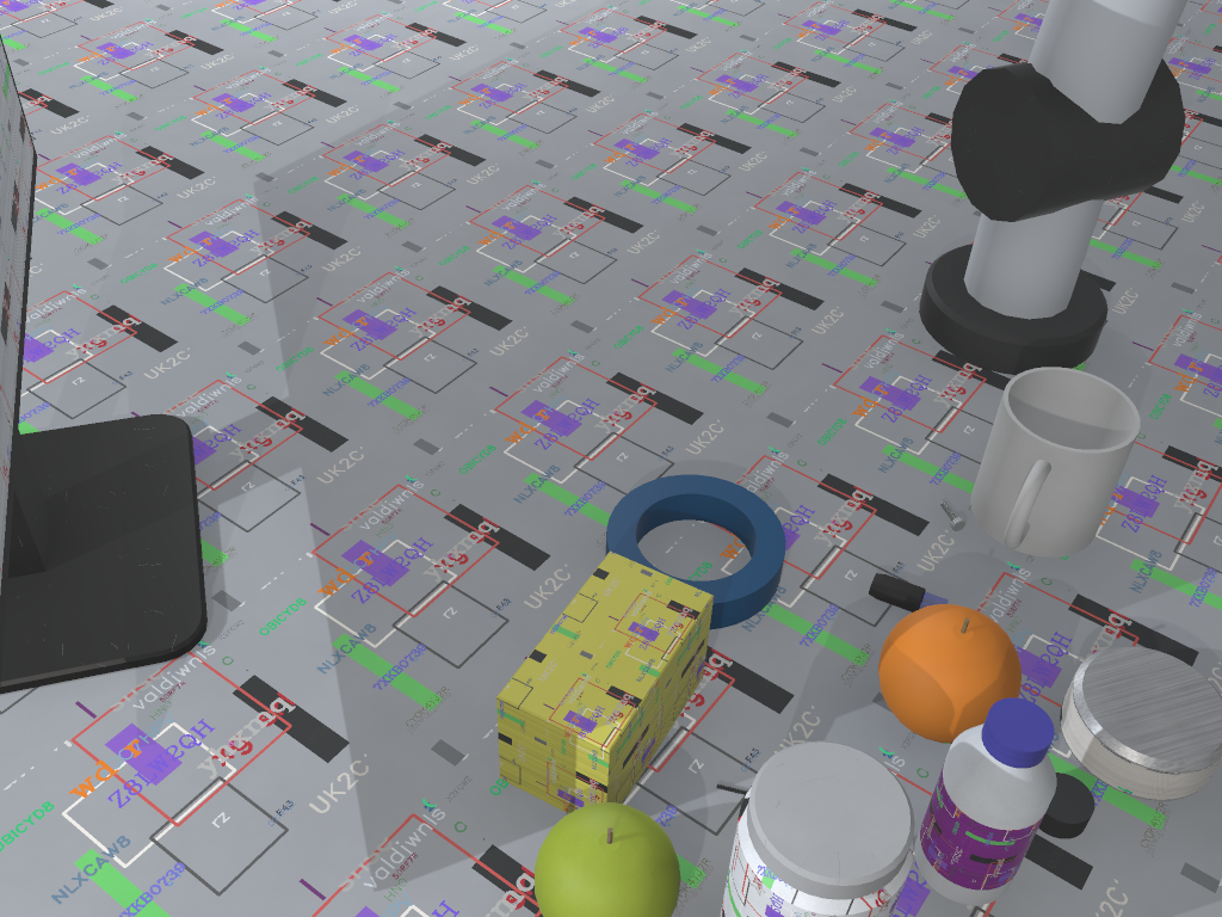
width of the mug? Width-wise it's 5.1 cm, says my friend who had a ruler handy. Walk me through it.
True span = 5.1 cm (your figure)
Answer: 5.1 cm
